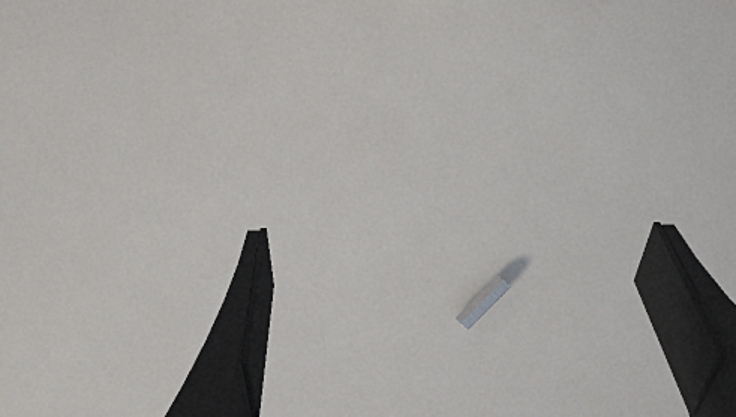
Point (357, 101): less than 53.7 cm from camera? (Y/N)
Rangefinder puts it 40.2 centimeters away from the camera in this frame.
Y

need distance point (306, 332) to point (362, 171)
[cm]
It comes to 10.3 cm.

